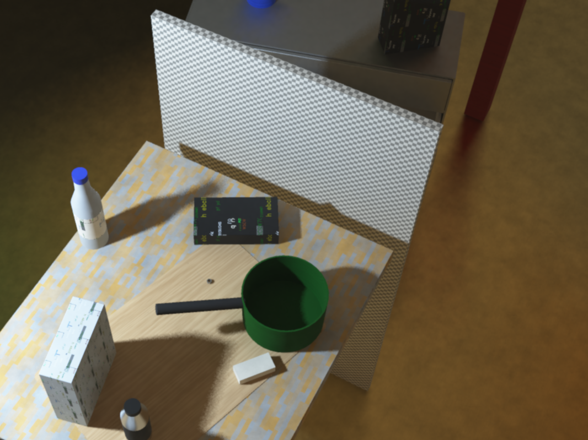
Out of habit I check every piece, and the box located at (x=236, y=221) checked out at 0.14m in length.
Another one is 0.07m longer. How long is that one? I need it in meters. 0.21
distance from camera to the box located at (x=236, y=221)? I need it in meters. 1.59
